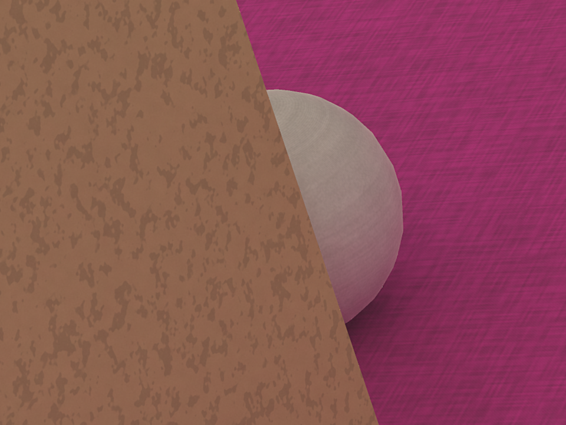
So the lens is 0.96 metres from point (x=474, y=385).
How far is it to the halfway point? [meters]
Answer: 0.48 metres
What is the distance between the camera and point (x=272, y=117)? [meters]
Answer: about 0.757 metres
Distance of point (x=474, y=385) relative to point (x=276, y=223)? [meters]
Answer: about 0.216 metres
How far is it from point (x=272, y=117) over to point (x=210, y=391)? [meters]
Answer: about 0.069 metres
